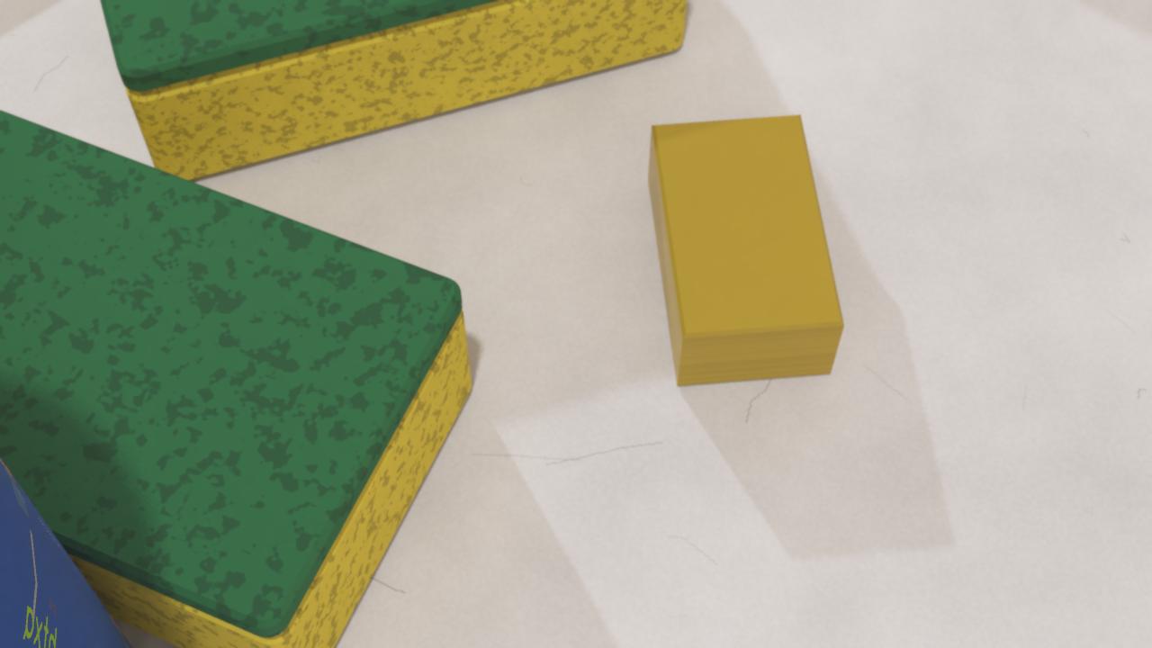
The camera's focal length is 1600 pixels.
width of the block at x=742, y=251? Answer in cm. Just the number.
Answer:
3.1
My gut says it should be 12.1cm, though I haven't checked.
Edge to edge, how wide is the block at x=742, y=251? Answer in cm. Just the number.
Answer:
3.1
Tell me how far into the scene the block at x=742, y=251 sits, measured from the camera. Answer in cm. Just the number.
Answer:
29.5
